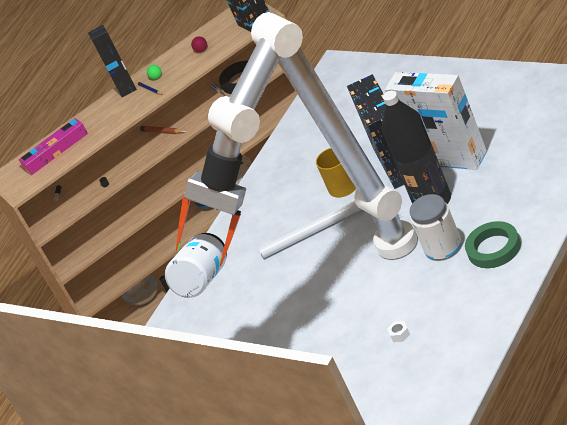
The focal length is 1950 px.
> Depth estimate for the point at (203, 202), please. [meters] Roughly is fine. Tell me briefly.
3.8 meters or so.
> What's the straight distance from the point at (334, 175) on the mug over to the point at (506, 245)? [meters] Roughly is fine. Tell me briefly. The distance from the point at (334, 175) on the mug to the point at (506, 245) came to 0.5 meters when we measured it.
It comes to 0.5 meters.
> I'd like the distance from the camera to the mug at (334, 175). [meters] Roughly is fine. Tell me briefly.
The camera is 4.5 meters from the mug at (334, 175).
